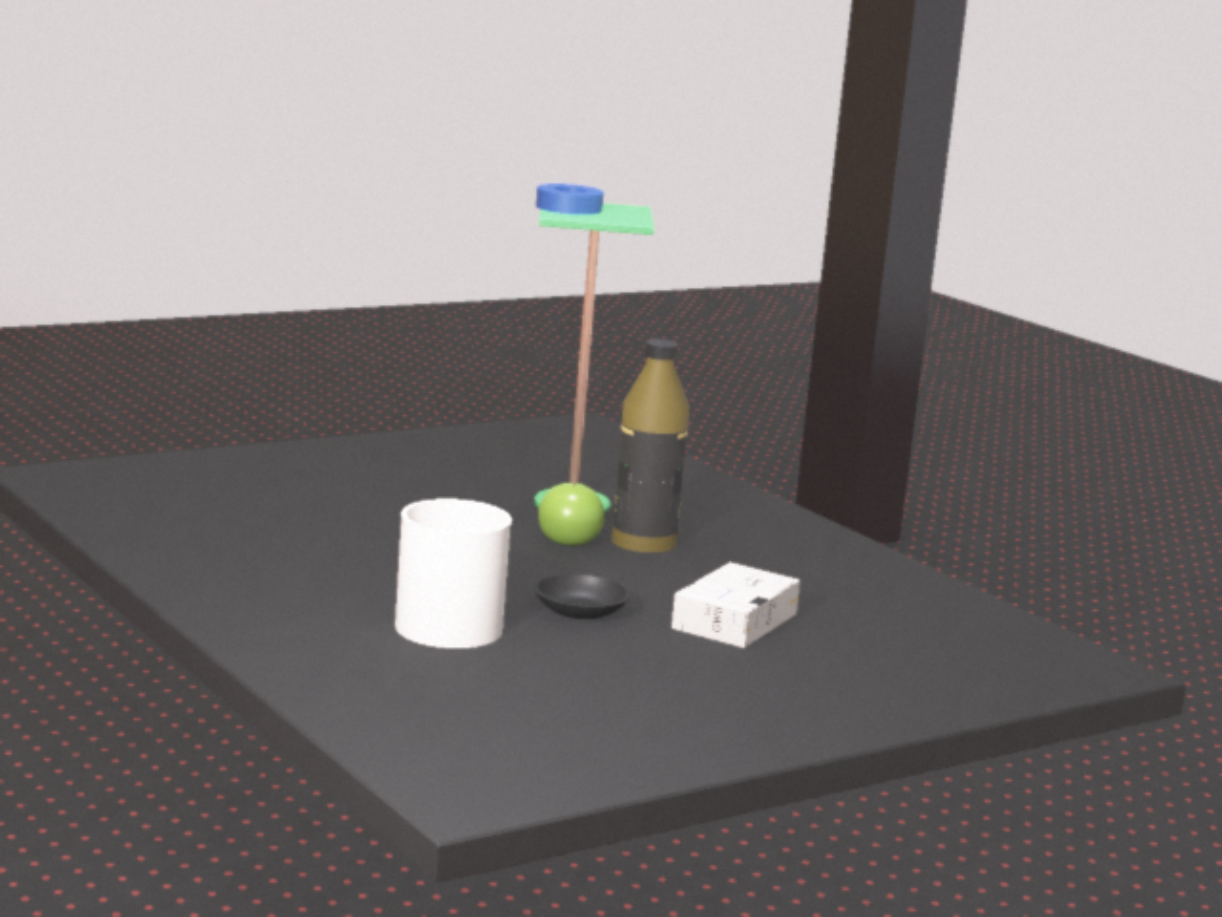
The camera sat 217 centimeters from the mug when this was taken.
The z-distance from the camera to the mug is 217 centimeters.
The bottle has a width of 7 centimeters.
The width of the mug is 11 centimeters.
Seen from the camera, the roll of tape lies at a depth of 255 centimeters.
